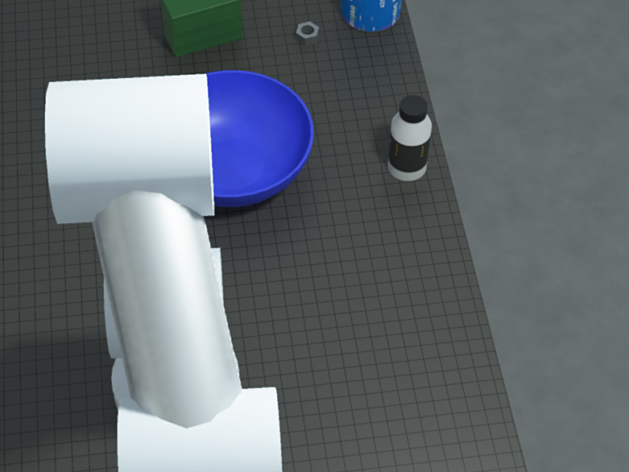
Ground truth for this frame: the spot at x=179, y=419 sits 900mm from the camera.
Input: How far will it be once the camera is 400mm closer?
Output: 500mm
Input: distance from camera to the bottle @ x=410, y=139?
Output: ~1517mm
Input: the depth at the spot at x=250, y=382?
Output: ~1415mm
